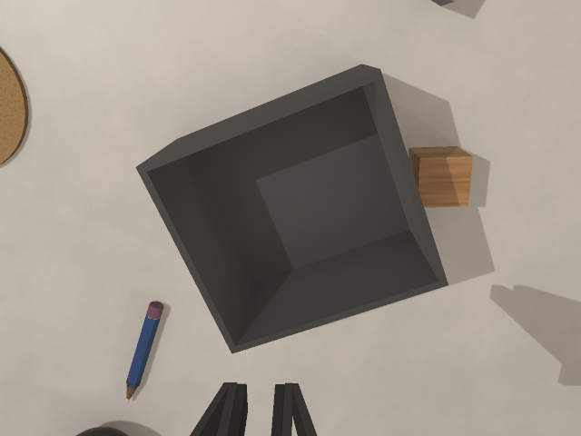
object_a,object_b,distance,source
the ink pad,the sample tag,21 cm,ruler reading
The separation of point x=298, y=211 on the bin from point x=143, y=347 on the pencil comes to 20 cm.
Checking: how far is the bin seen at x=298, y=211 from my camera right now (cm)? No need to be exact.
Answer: Roughly 40 cm.
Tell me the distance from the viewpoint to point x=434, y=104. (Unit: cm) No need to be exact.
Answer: Roughly 37 cm.
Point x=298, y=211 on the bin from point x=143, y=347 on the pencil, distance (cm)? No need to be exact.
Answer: 20 cm.
